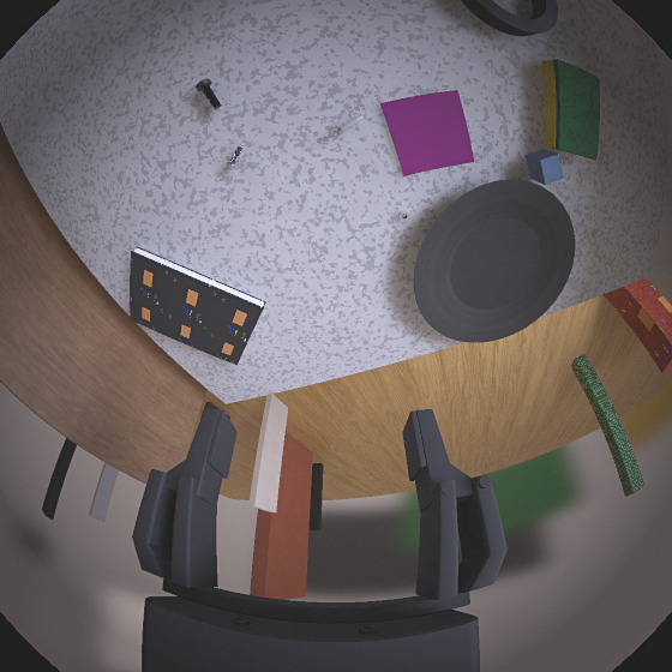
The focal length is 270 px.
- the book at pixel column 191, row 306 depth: 326 mm
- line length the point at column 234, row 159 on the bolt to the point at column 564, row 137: 329 mm
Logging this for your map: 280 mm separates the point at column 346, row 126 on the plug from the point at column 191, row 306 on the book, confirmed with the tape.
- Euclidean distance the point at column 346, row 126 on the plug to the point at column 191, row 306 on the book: 280 mm
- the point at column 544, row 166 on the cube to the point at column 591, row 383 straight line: 1968 mm
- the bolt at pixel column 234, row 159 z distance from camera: 203 mm
